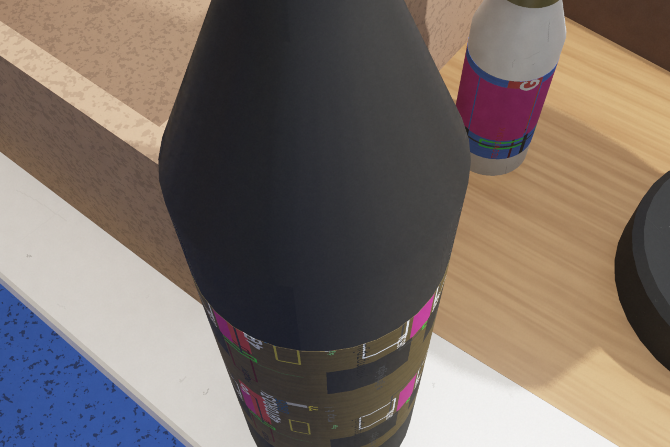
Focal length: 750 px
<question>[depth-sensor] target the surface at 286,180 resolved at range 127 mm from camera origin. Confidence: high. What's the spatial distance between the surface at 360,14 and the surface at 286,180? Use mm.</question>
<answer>Straight line: 31 mm.</answer>
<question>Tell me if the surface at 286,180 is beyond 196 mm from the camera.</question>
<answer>No.</answer>
